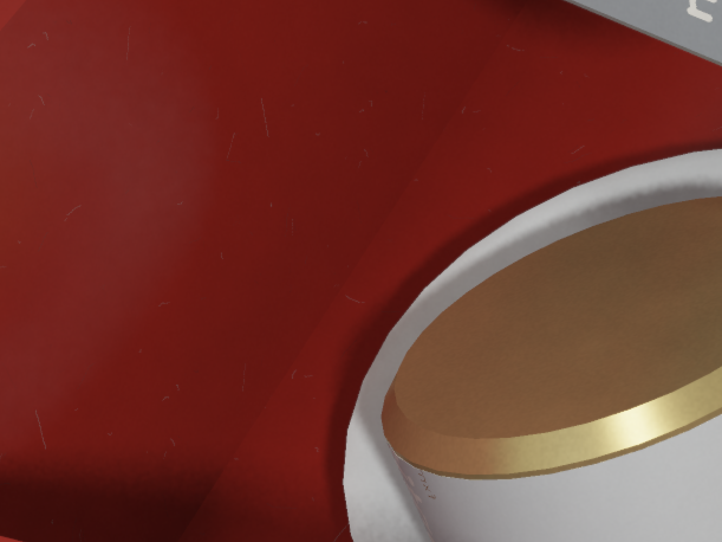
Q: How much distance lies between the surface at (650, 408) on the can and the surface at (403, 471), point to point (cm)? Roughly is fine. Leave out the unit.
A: 5
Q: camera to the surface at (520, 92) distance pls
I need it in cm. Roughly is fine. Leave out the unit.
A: 54
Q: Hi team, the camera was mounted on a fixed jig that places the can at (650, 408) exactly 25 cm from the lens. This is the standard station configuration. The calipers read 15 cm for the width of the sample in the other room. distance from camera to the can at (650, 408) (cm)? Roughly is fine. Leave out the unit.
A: 25
